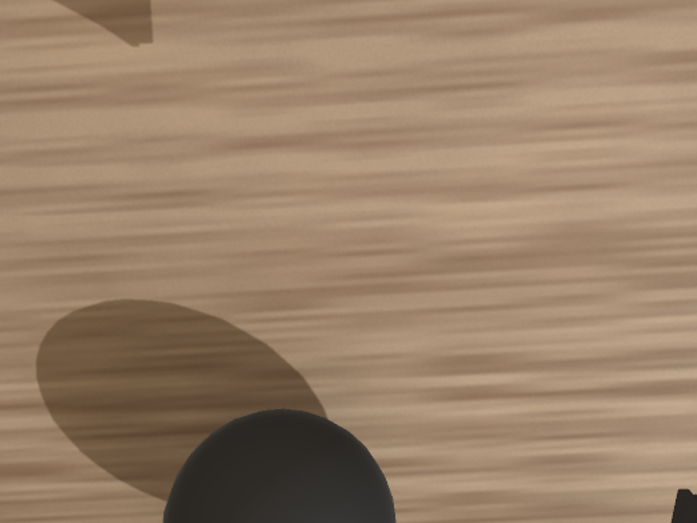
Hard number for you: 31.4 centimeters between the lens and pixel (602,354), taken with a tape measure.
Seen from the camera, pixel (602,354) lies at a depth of 31.4 centimeters.
